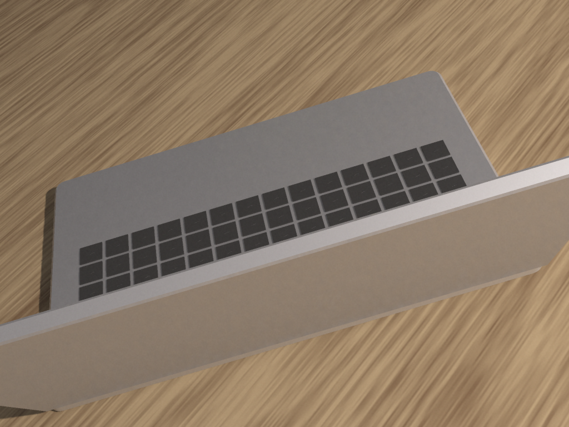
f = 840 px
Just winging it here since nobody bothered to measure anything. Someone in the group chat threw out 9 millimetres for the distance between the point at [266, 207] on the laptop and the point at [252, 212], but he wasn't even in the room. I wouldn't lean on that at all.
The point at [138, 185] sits 625 millimetres from the camera.
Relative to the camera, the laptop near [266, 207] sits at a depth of 574 millimetres.
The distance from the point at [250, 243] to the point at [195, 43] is 289 millimetres.
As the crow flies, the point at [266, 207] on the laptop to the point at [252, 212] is 11 millimetres.
